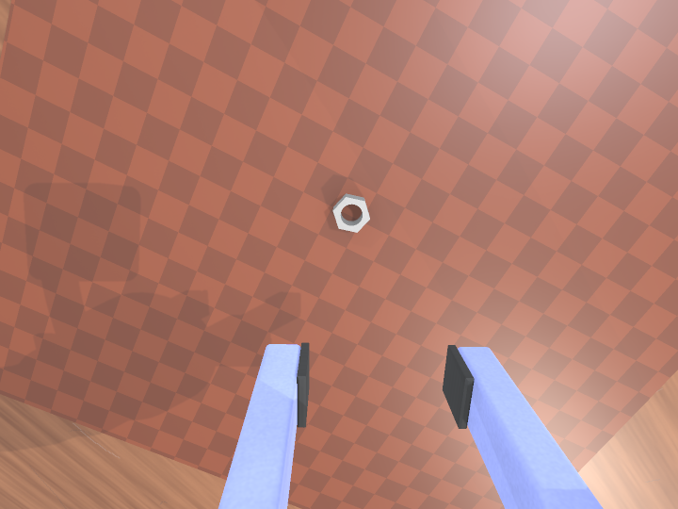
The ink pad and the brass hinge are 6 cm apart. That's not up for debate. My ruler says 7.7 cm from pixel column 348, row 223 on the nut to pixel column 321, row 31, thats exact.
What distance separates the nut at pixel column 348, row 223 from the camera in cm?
17.6 cm.
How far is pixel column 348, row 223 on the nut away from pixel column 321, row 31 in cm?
7.7 cm.
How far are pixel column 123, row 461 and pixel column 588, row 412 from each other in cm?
26.4 cm.
